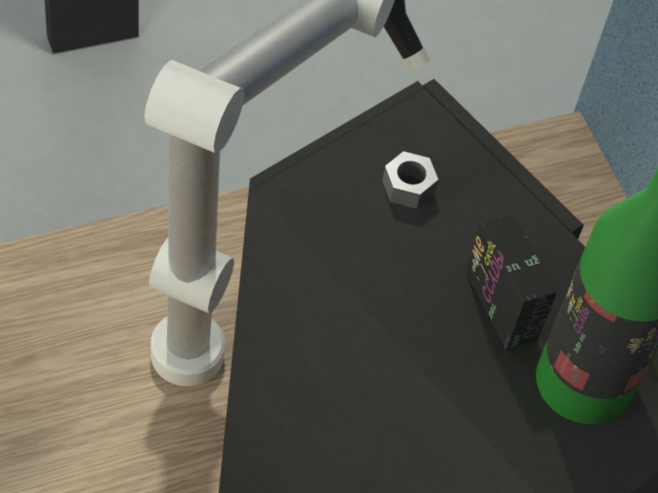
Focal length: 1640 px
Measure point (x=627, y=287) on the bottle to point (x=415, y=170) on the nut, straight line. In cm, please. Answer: 30.3 centimeters
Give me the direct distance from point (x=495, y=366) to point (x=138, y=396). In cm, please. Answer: 71.9 centimeters
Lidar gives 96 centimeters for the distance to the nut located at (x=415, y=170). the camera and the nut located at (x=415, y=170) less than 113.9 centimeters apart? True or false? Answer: true
